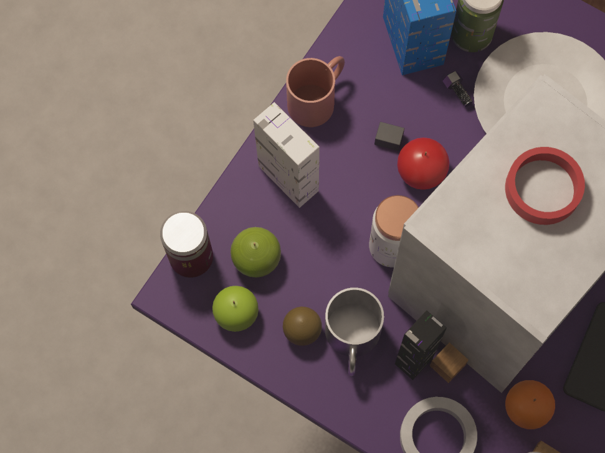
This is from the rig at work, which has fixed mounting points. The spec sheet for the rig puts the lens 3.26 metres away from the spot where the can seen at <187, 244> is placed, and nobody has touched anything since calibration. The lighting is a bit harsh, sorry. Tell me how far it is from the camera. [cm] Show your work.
Distance from the camera = 326.0 cm, as given
Answer: 326.0 cm
